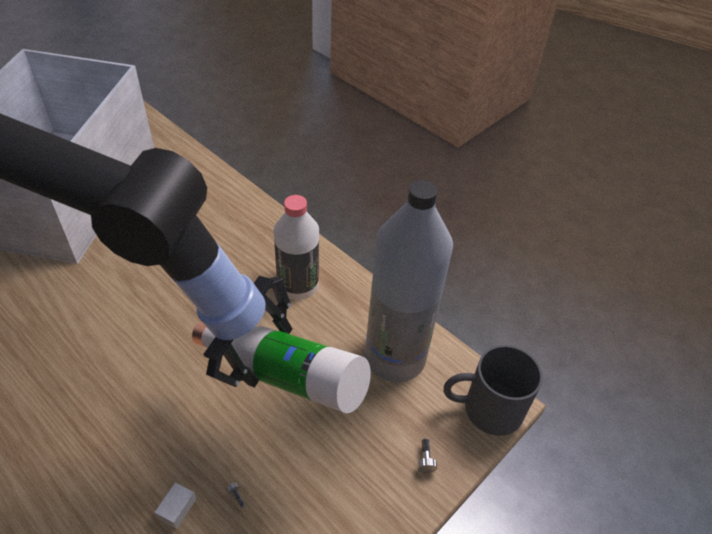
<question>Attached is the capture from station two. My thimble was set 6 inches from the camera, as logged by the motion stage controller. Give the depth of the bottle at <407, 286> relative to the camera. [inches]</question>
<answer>Somewhere near 28.4 inches.</answer>
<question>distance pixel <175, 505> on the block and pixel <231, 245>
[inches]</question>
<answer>About 16.9 inches apart.</answer>
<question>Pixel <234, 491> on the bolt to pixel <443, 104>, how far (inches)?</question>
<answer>The distance is about 72.9 inches.</answer>
